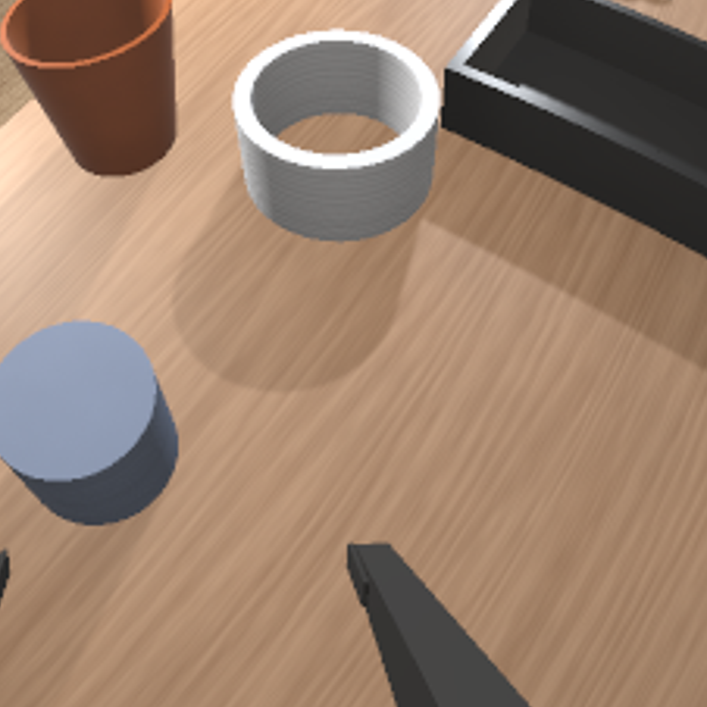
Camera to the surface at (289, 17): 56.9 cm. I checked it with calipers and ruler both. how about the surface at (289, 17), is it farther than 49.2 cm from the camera yes
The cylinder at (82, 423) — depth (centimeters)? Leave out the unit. 33.7
